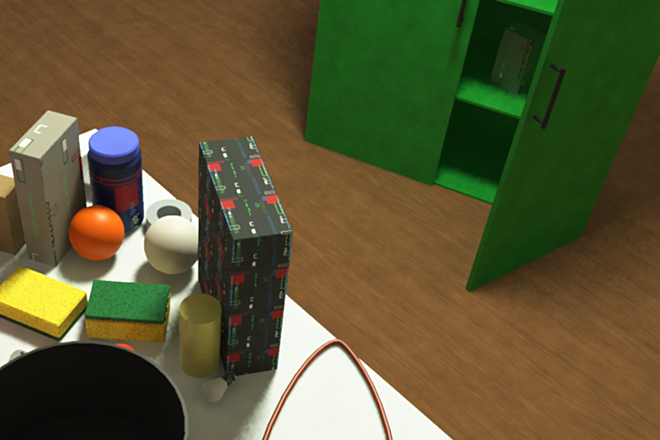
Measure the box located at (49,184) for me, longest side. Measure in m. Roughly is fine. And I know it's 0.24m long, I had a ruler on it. 0.24m.
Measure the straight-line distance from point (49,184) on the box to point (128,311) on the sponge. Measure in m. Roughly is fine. Roughly 0.23m.
